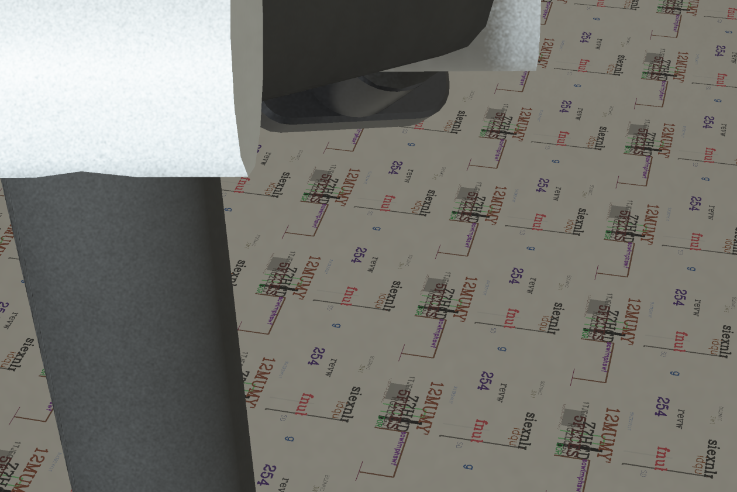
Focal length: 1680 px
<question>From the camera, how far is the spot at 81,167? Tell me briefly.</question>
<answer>Estimated at 37.5 centimeters.</answer>
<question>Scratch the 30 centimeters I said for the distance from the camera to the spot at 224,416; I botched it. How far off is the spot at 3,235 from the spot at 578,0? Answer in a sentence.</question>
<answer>That's roughly 117.9 centimeters.</answer>
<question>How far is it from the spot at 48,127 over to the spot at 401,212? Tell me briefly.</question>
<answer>Somewhere around 223 centimeters.</answer>
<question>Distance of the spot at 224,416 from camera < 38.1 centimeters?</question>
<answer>No.</answer>
